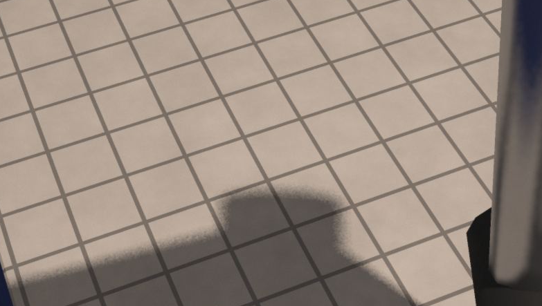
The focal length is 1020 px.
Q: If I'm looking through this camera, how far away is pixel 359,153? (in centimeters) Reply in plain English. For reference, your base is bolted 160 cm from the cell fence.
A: The distance between the lens and pixel 359,153 is 83.2 cm.
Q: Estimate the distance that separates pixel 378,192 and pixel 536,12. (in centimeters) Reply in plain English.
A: A string stretched from pixel 378,192 to pixel 536,12 would measure 43.1 cm.
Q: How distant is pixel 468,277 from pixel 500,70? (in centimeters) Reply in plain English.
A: The distance from pixel 500,70 to pixel 468,277 is 34.7 cm.
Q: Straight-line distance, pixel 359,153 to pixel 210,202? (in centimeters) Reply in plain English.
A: Straight-line distance, pixel 359,153 to pixel 210,202: 13 cm.
